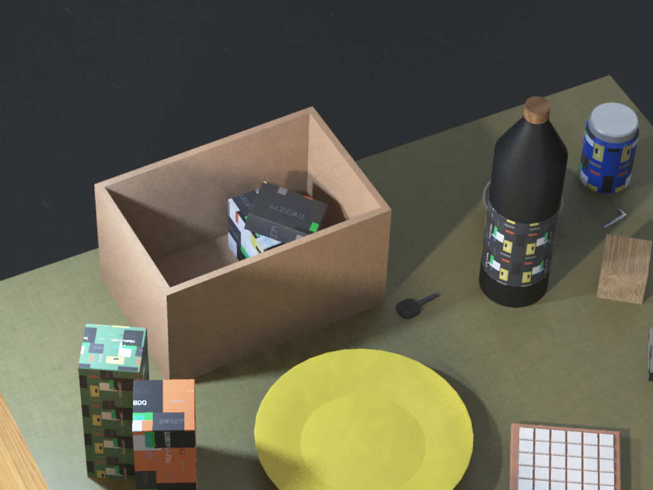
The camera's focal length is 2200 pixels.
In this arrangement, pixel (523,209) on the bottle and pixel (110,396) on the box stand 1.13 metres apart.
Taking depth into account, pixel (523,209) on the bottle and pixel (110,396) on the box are 1.13 metres apart.
